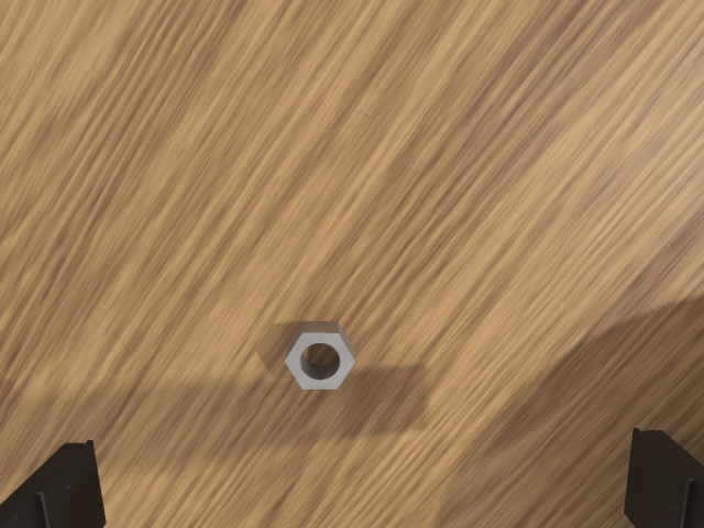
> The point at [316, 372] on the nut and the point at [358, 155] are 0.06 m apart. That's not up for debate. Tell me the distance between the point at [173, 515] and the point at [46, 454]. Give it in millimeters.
42 mm.
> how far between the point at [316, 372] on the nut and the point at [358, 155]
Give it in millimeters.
60 mm.
